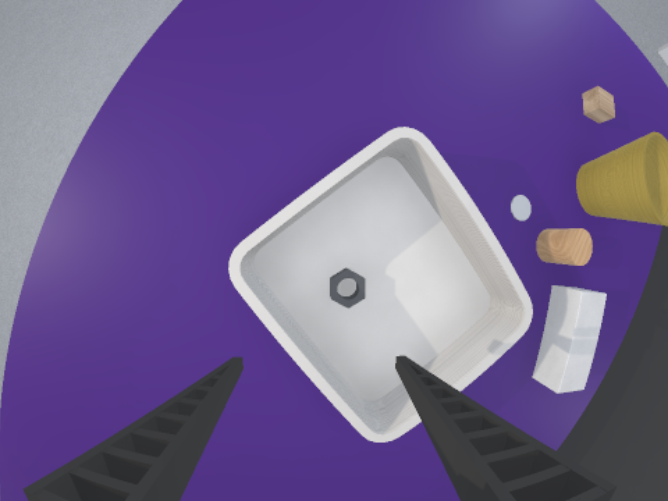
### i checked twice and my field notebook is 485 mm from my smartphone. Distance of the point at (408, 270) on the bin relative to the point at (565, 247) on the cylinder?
139 mm

